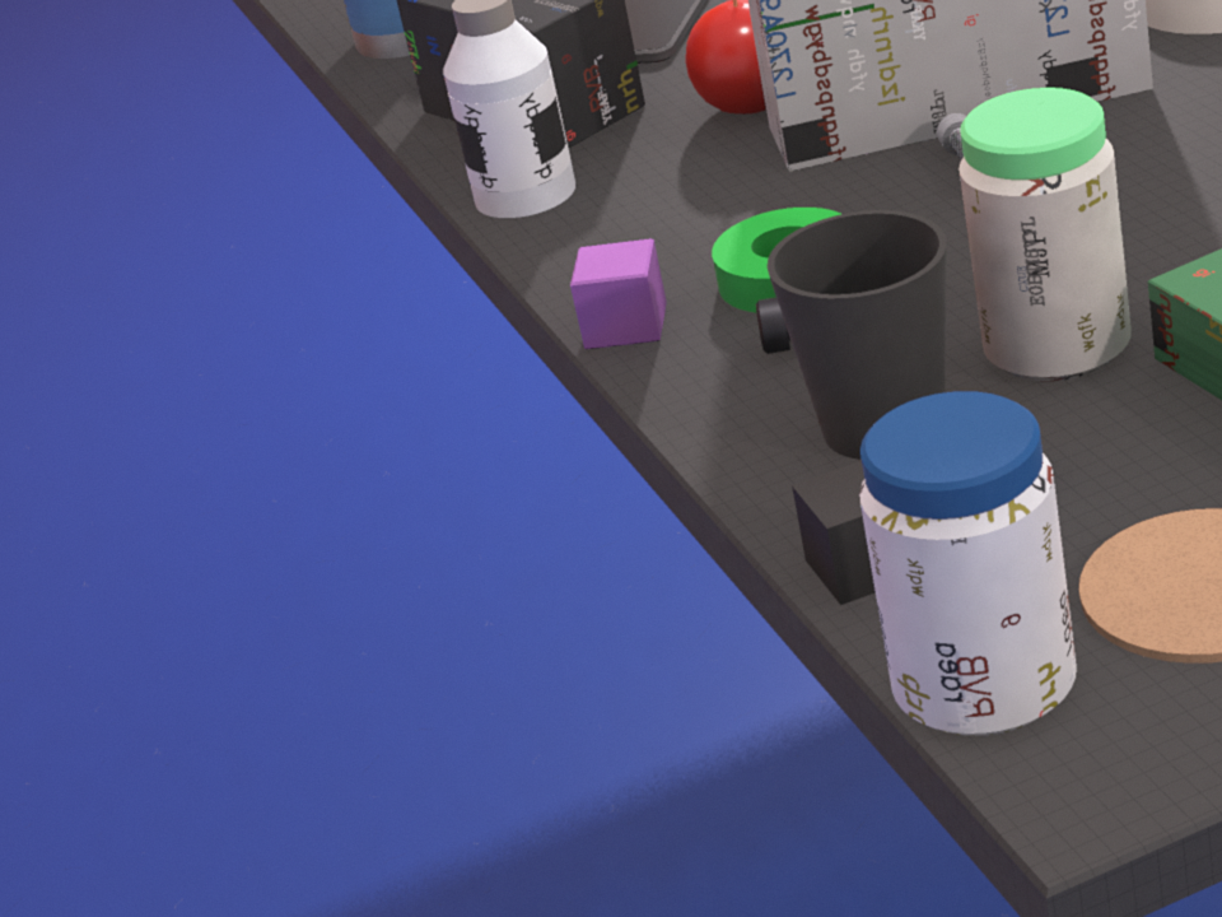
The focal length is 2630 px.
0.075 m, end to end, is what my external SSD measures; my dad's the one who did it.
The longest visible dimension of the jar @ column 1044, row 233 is 0.124 m.
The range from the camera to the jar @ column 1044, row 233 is 1.092 m.
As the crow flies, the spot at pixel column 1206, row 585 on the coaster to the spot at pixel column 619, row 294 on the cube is 0.344 m.
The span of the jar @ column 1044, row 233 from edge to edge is 0.064 m.
